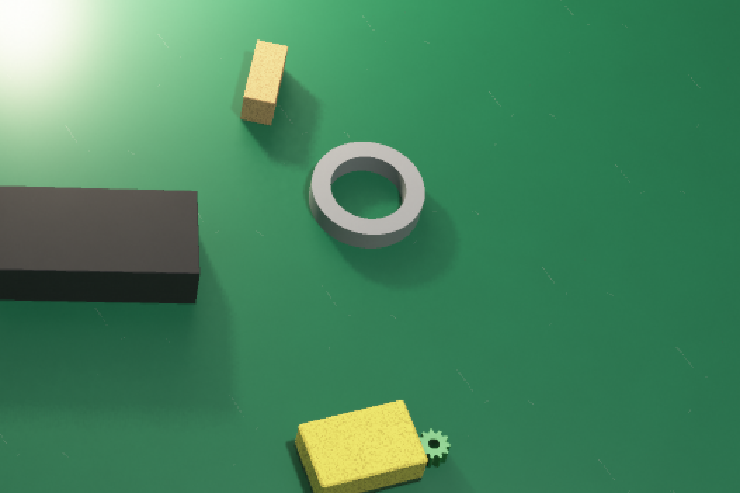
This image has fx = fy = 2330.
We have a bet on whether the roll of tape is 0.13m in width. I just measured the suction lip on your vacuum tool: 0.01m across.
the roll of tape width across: 0.11m
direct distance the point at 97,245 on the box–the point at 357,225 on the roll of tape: 0.26m
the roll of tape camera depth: 2.28m
